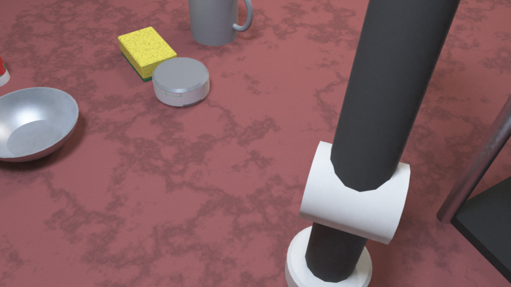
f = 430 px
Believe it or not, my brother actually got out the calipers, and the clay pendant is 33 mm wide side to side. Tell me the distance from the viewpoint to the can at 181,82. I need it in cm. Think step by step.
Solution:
Physical size ~ 8.2 cm
Endpoints: (153, 84), (209, 79)
Size in the image = sqrt((209 - 153)**2 + (84 - 79)**2) = 56 px
Depth = focal length * physical size / size in the image = 430 * 8.2 / 56 = 63.0 cm
